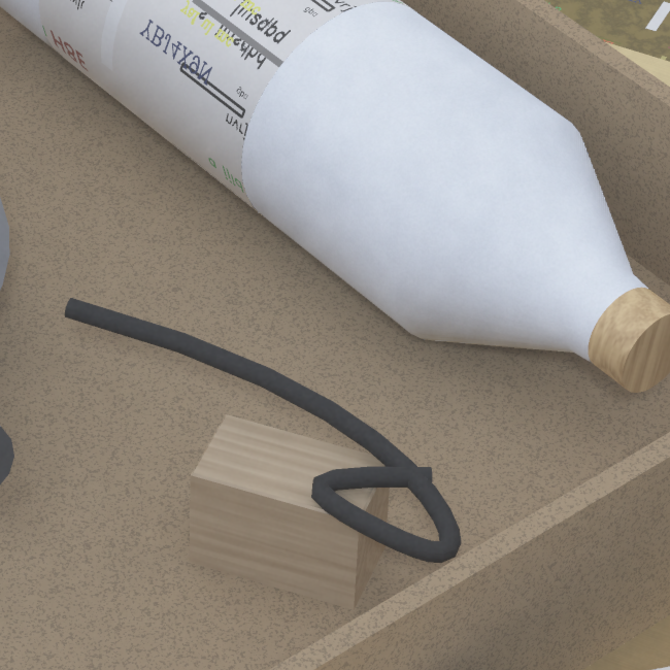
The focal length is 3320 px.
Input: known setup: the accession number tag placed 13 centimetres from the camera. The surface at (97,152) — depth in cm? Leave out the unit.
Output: 119.8
